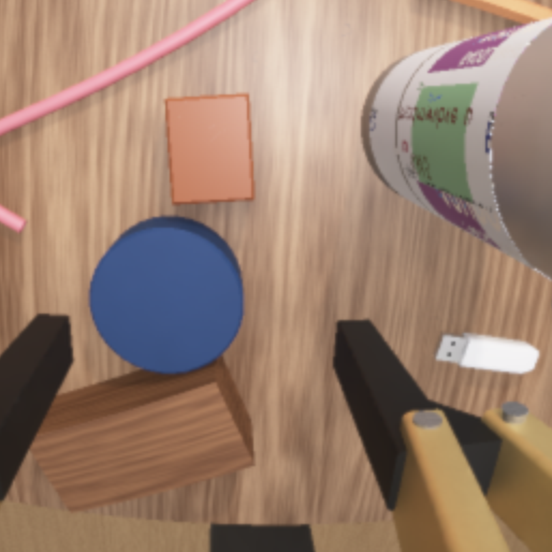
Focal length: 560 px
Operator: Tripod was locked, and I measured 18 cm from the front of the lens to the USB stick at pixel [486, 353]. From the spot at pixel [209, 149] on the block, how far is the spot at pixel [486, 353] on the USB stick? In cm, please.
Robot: 11.2
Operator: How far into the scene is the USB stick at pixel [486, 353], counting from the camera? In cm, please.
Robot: 18
